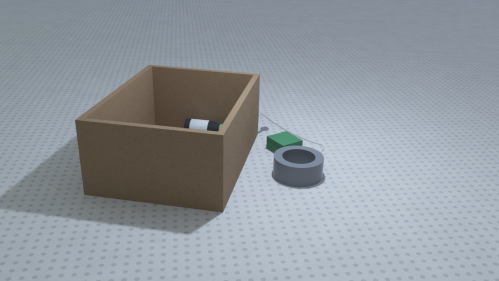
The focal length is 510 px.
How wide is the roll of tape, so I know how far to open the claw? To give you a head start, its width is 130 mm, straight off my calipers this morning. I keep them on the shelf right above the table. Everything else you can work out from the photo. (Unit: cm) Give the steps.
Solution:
True size = 13.0 cm (from the question)
No estimate is needed, so the answer is 13.0 cm.
